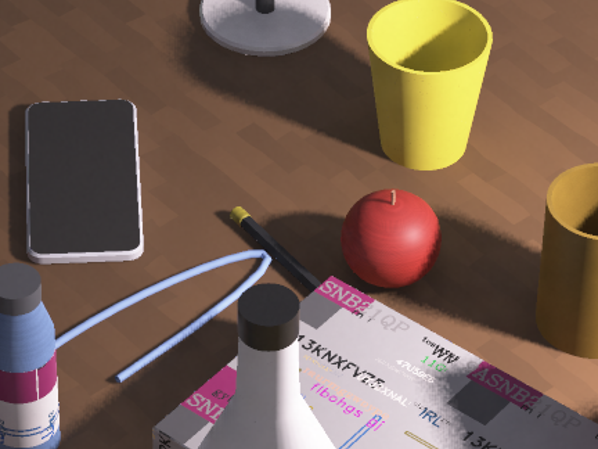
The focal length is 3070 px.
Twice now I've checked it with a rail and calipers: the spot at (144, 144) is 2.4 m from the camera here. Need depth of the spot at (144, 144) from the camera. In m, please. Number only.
2.4

